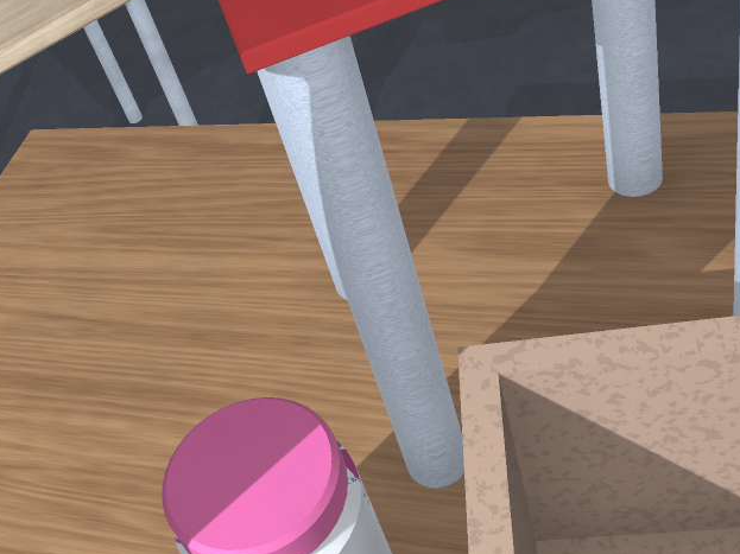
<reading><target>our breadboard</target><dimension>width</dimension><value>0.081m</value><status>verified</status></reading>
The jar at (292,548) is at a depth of 0.305m.
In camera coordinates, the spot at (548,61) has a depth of 1.811m.
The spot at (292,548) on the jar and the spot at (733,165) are 0.376m apart.
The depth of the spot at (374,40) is 1.976m.
